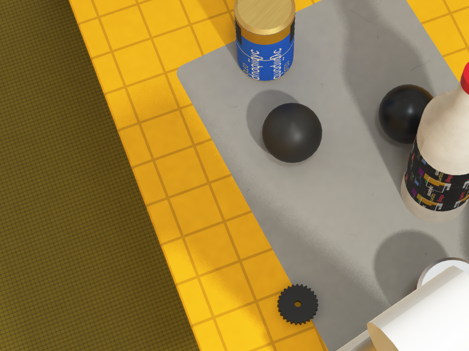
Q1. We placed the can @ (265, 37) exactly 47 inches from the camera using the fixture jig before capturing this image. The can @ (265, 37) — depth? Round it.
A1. 47 inches

